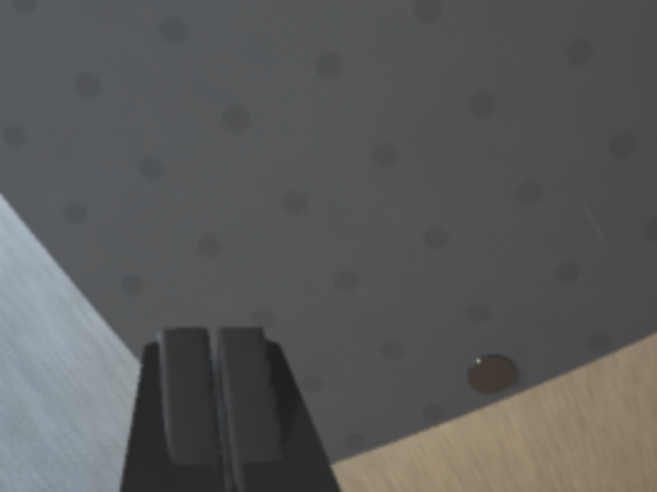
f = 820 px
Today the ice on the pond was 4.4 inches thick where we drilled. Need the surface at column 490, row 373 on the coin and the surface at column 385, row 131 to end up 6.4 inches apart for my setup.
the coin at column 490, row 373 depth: 16.5 inches
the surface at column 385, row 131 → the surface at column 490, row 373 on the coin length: 5.7 inches
